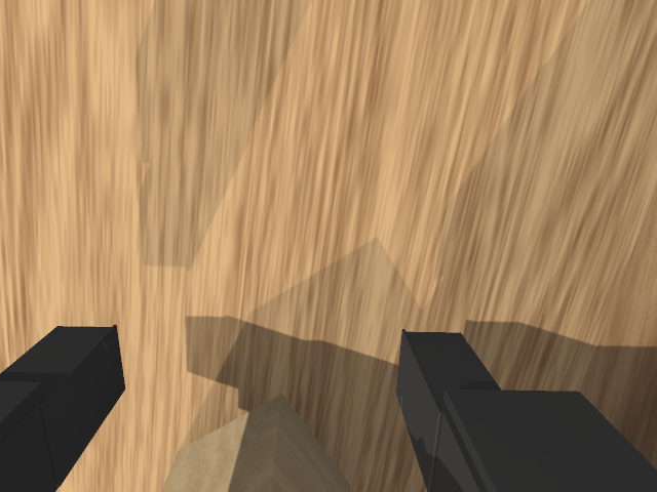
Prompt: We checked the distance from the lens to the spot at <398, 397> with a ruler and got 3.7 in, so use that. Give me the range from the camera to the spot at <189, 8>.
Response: It's 3.5 in away.

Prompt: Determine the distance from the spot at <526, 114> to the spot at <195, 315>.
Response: 3.8 in

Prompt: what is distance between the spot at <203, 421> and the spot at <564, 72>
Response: Straight line: 5.1 in.

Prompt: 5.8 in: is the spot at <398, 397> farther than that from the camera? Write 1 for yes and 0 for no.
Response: 0

